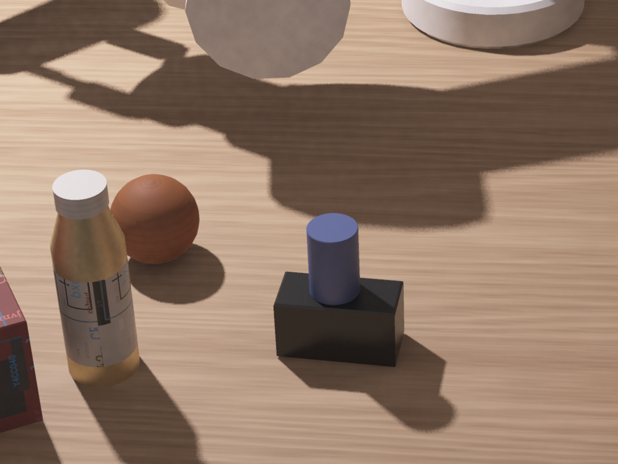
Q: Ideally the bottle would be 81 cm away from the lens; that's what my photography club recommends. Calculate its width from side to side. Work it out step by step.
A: Distance from the camera ≈ 102.3 cm
Opposite edges: (55, 283), (128, 273)
Size in the image = √((128 − 55)² + (283 − 273)²) = 74 px
Focal length ≈ 1810 px
True size = distance from the camera × size in the image ÷ focal length = 102.3 × 74 ÷ 1810 = 4.2 cm
